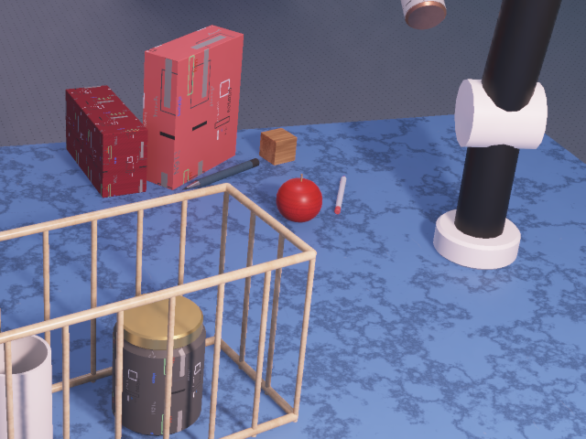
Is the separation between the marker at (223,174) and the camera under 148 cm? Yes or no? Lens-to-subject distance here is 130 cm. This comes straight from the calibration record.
yes
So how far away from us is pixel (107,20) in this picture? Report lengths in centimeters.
352 cm
